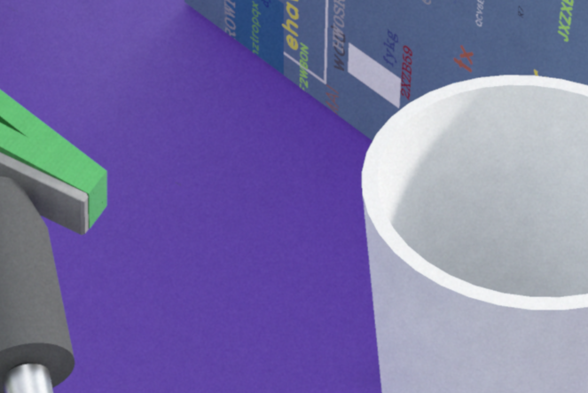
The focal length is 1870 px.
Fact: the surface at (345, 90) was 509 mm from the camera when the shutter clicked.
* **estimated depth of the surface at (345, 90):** 509 mm.
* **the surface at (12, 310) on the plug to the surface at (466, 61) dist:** 254 mm.
